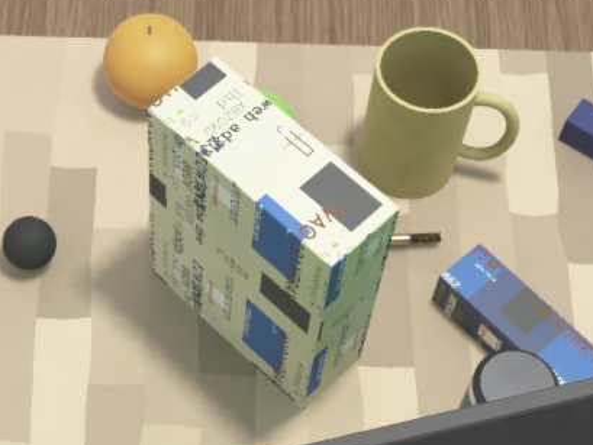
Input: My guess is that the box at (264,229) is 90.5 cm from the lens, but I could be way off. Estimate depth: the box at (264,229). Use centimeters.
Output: 84.4
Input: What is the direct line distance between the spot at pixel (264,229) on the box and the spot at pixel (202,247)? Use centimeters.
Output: 9.9
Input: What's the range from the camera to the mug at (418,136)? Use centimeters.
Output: 101.1
